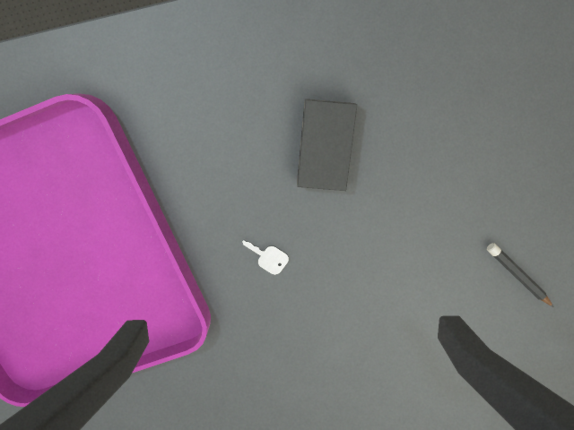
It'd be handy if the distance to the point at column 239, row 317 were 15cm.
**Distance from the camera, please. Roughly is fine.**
49cm

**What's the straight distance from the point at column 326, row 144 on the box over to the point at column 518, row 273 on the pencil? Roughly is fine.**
26cm

